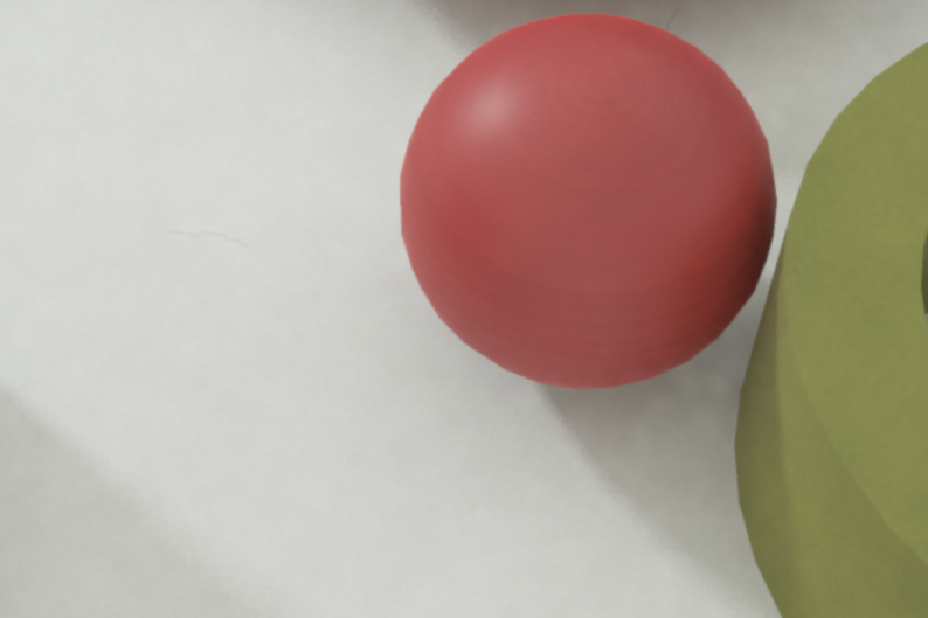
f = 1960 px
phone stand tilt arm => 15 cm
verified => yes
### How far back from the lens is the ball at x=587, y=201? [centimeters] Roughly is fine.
27 cm.

